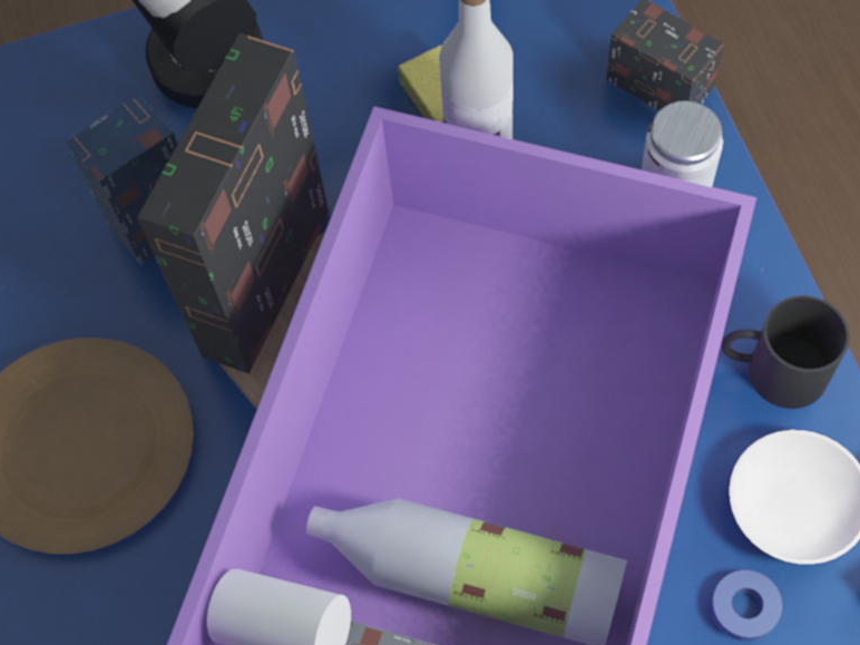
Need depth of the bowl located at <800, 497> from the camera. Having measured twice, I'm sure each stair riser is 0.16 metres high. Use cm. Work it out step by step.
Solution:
True span: about 14.1 cm
Edges: (750, 446), (850, 547)
Apparent span = sqrt((850 - 750)^2 + (547 - 446)^2) = 142 px
Focal length: about 1390 px
Depth = focal length * true span / apparent span = 1390 * 14.1 / 142 = 138.0 cm
